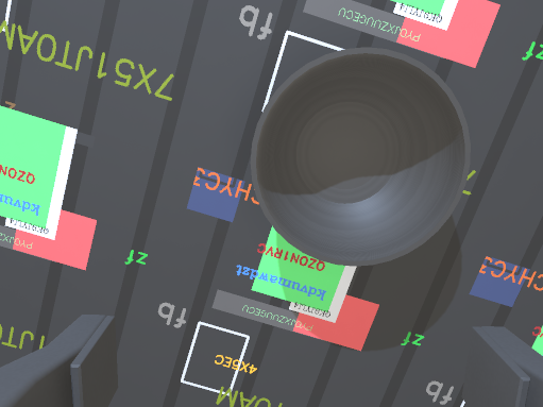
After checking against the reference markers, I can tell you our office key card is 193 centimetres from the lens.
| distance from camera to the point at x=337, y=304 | 32 centimetres. |
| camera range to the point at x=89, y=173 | 30 centimetres. |
